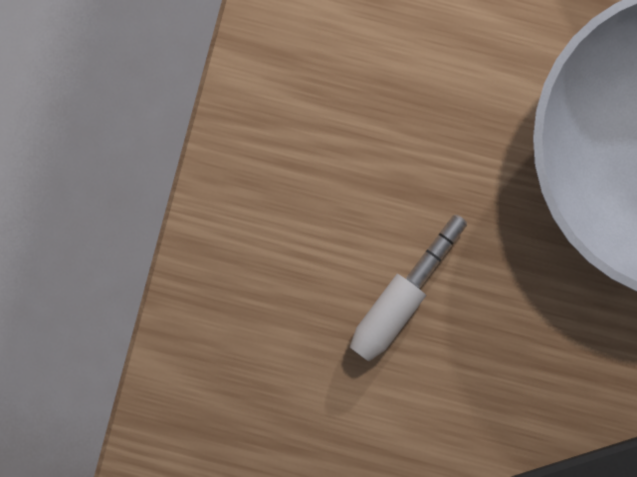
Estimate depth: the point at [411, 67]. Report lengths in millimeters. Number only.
493

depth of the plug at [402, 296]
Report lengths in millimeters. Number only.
475

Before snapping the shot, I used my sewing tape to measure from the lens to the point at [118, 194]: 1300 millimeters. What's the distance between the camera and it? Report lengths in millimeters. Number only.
1300

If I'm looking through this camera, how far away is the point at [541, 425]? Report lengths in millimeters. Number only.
493

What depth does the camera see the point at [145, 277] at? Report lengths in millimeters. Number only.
1295

